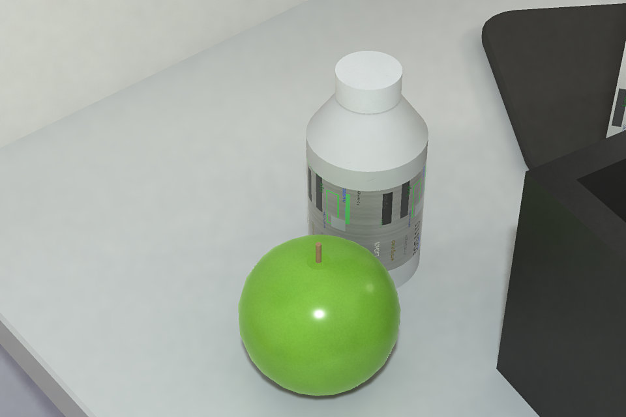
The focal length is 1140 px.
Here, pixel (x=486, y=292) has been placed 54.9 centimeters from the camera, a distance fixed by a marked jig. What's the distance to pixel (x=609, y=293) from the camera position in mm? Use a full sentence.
The camera is separated from pixel (x=609, y=293) by 415 millimeters.
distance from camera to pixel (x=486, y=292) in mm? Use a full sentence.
The camera depth at pixel (x=486, y=292) is 549 millimeters.
